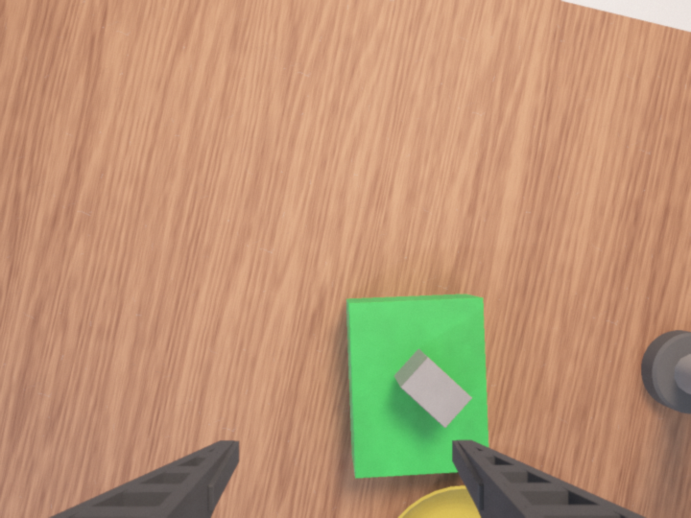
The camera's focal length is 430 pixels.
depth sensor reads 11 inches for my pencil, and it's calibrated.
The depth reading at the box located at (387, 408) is 16.7 inches.
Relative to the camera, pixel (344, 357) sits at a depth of 18.8 inches.
